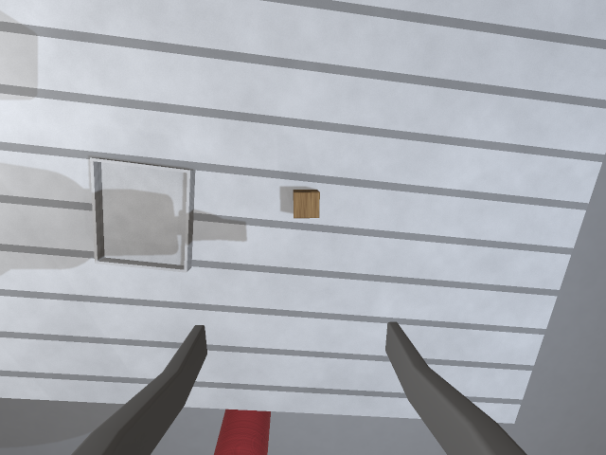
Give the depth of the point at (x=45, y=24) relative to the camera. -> 22.9 centimeters.
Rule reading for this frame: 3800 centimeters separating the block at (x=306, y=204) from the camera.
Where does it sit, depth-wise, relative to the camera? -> That 3800 centimeters doesn't fit this picture. I'd estimate 24.8 centimeters.
